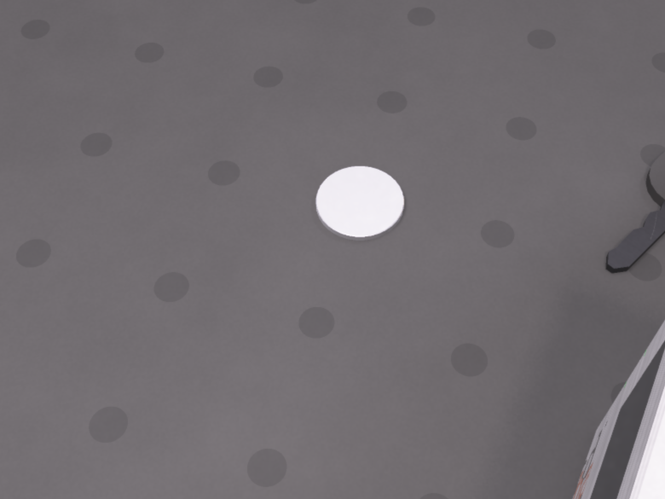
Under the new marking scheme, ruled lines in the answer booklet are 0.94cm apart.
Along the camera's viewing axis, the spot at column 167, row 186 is 22cm out.
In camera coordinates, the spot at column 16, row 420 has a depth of 18cm.
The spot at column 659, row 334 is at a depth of 14cm.
